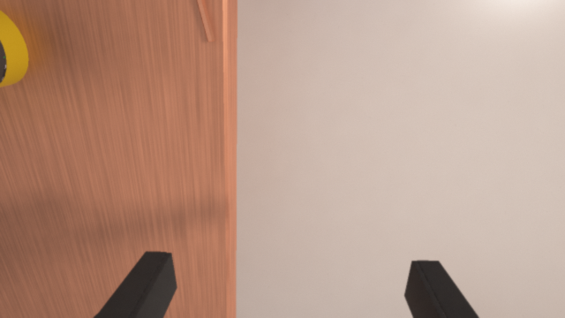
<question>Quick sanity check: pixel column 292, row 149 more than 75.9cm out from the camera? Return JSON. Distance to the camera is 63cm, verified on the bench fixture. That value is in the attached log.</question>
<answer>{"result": false}</answer>
